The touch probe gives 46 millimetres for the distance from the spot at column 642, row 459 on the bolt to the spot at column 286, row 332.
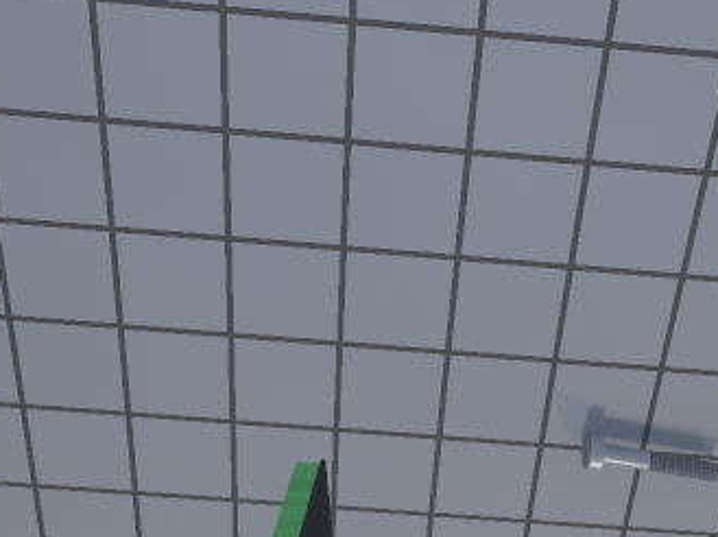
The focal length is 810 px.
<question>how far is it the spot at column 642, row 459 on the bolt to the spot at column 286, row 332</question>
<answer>46 millimetres</answer>
